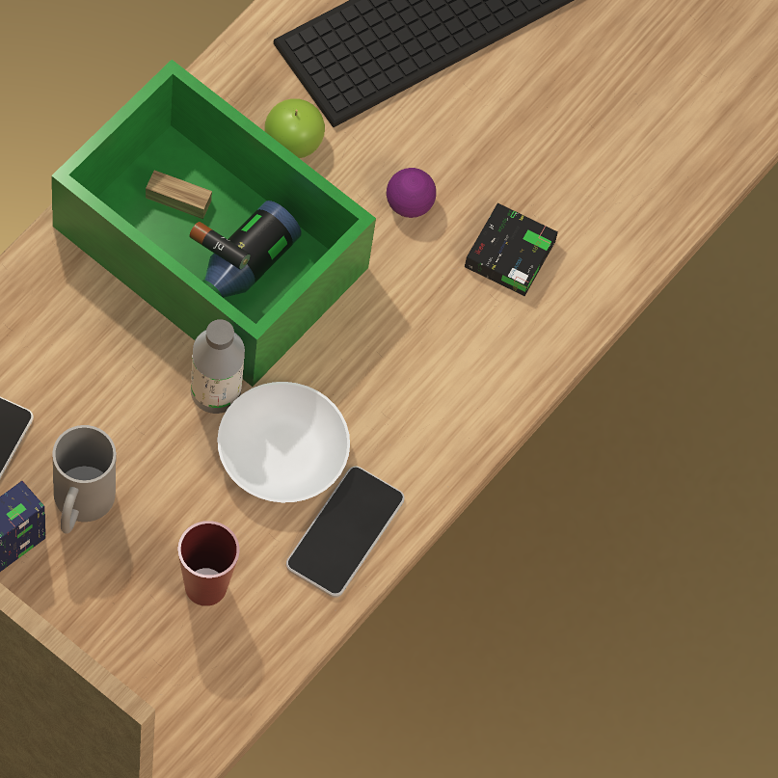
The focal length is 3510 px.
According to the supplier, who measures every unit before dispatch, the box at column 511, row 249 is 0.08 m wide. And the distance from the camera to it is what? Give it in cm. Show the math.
Actual size ≈ 8.0 cm (your figure)
Endpoints: (480, 234), (542, 265)
Apparent size = √((542 - 480)² + (265 - 234)²) = 69 px
Depth = focal length × actual size / apparent size = 3510 × 8.0 / 69 = 407.0 cm
